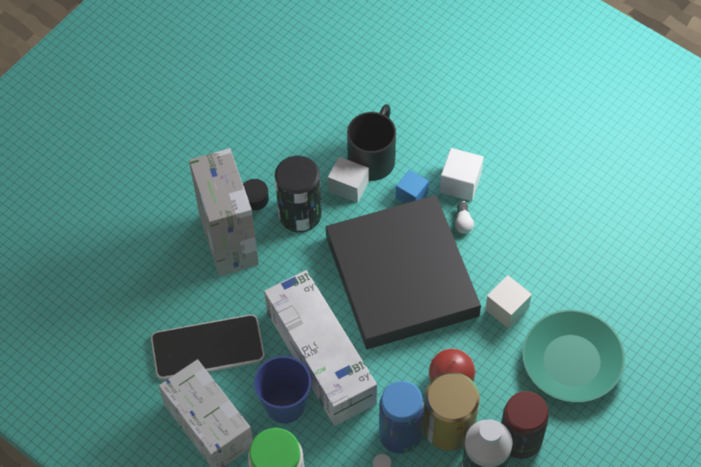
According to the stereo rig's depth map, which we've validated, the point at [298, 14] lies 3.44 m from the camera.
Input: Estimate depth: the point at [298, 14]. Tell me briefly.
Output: That's 3.44 m.
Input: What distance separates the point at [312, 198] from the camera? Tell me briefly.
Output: 3.06 m.
